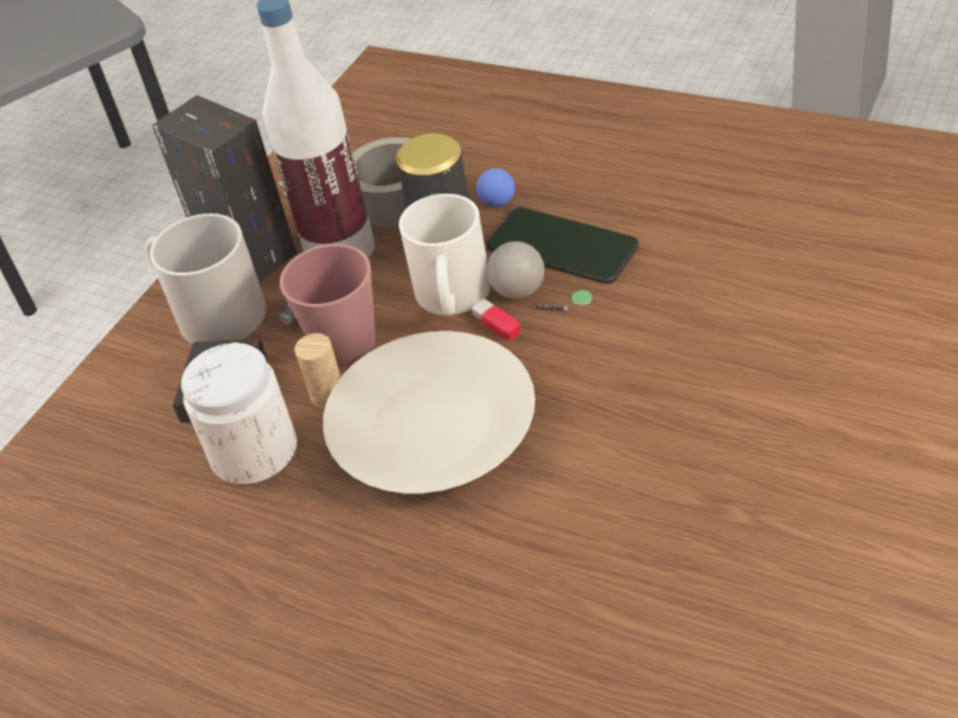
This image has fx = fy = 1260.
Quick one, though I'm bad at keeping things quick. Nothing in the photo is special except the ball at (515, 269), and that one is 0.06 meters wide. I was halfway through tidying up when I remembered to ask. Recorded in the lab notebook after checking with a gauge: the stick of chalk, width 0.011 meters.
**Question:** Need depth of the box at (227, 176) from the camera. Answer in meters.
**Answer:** 1.37 meters

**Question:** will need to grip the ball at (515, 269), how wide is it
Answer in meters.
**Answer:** 0.06 meters

